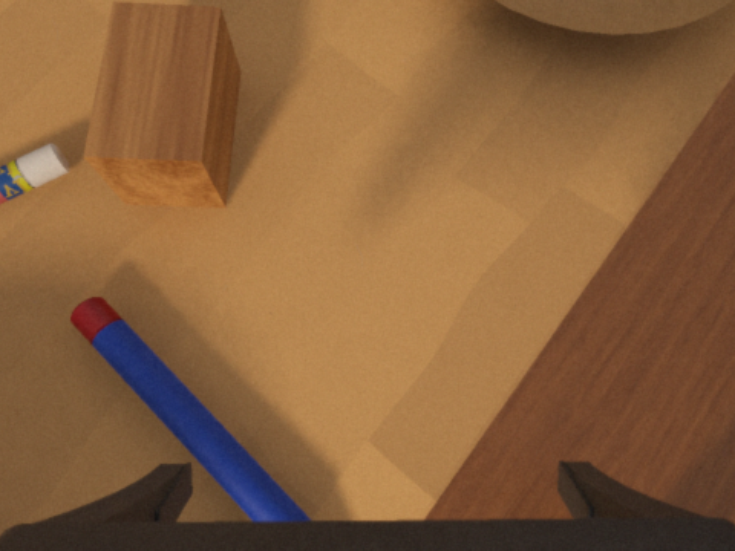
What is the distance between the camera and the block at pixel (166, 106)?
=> Around 0.218 m
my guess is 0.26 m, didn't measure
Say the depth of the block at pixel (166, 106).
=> Around 0.218 m
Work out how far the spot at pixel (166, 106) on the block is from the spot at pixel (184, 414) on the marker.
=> Around 0.102 m
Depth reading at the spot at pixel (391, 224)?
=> Around 0.246 m
